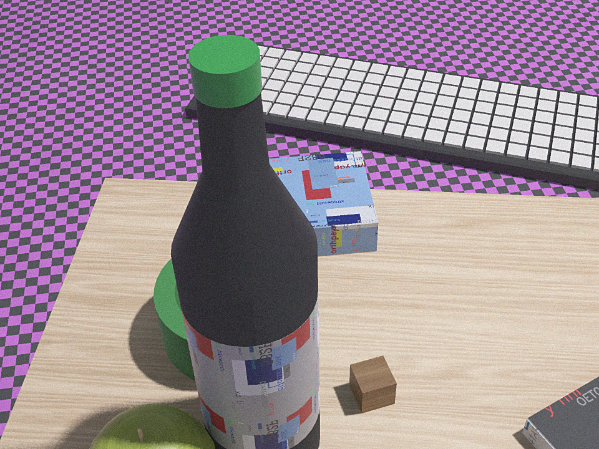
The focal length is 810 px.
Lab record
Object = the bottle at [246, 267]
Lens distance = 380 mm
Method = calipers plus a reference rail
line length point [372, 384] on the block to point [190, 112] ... 368 mm
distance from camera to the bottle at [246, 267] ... 380 mm
